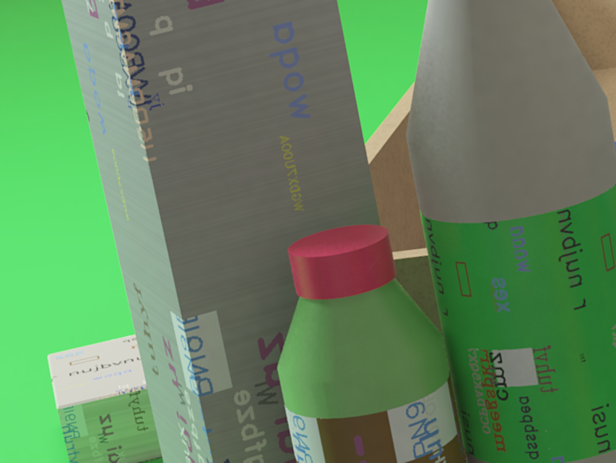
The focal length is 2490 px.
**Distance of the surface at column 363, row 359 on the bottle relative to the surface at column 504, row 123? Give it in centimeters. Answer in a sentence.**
The 3D distance between the surface at column 363, row 359 on the bottle and the surface at column 504, row 123 comes to 7.9 cm.

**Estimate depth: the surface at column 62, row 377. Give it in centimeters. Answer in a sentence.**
The distance between the lens and the surface at column 62, row 377 is 94.6 cm.

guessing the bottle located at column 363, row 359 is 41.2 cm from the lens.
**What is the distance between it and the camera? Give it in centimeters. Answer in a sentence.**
In camera coordinates, the bottle located at column 363, row 359 has a depth of 71.5 cm.

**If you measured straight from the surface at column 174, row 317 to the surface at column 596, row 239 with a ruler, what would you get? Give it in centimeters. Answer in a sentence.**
The surface at column 174, row 317 and the surface at column 596, row 239 are 13.3 cm apart.

